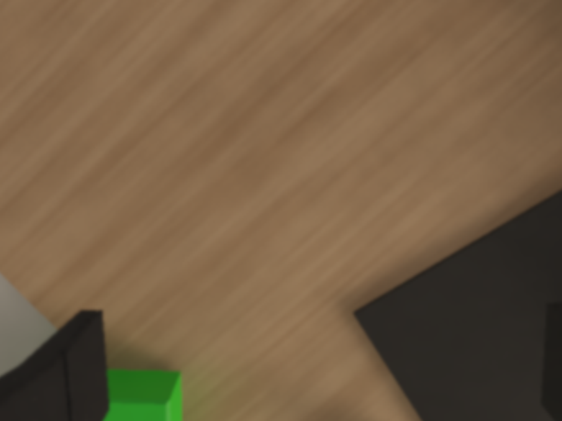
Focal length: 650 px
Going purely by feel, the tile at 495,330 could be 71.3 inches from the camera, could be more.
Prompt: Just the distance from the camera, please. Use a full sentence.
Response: Seen from the camera, the tile at 495,330 lies at a depth of 8.5 inches.

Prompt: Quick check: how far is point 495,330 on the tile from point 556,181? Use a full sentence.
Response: Taking depth into account, point 495,330 on the tile and point 556,181 are 2.1 inches apart.

